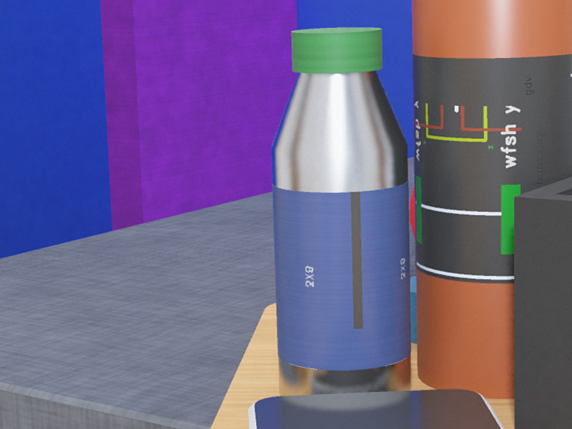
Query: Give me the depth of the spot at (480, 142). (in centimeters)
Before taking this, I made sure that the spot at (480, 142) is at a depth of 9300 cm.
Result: About 49.3 cm, going by the photo. Is 9300 cm a typo?
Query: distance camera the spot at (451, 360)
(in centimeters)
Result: 51.2 cm
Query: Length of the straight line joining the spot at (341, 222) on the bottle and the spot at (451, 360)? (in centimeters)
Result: 6.8 cm
